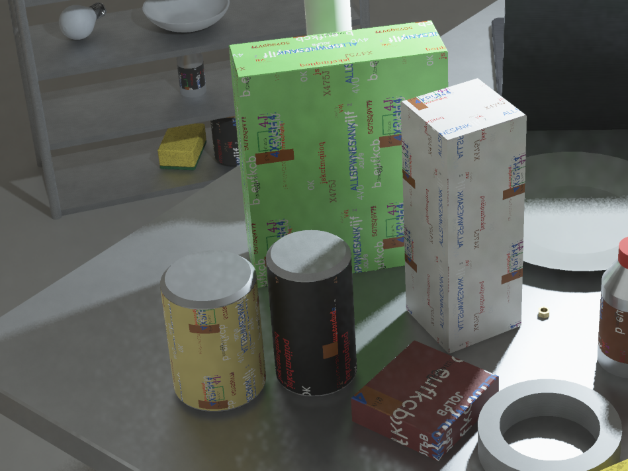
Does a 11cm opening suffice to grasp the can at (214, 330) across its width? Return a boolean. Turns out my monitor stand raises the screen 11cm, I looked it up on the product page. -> true
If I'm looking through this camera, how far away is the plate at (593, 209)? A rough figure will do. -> I'd estimate 143cm.
